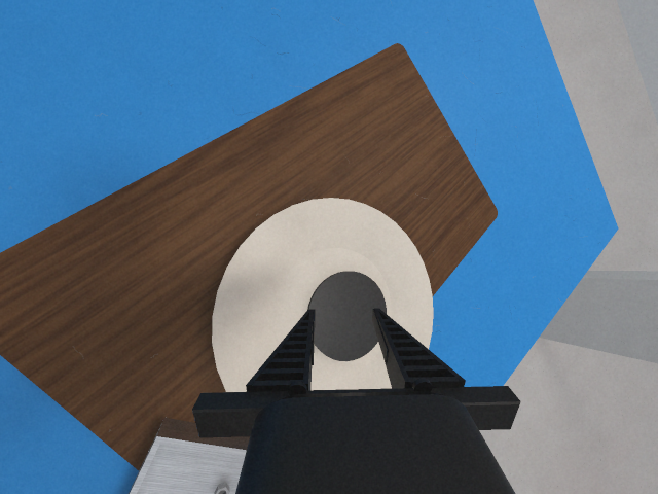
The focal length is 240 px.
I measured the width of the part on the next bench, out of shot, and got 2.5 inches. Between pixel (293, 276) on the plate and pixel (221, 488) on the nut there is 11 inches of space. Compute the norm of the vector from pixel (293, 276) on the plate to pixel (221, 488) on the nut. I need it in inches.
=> I'll go with the given 11 inches.
